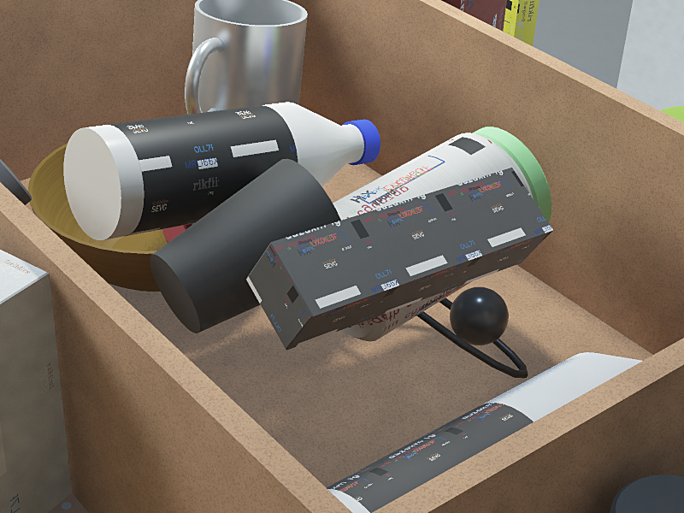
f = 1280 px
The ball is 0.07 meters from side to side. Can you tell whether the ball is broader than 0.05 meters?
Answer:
yes
